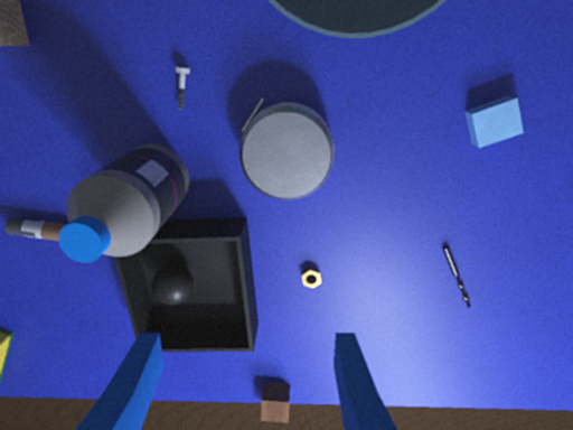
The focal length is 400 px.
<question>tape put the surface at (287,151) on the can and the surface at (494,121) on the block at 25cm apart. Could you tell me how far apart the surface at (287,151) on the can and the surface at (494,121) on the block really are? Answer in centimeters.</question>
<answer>Using the given value, 25 centimetres.</answer>
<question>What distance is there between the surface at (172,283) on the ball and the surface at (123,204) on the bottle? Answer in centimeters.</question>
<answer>18.6 centimetres</answer>
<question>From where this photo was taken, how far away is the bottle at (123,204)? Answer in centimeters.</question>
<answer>The depth is 40.5 centimetres.</answer>
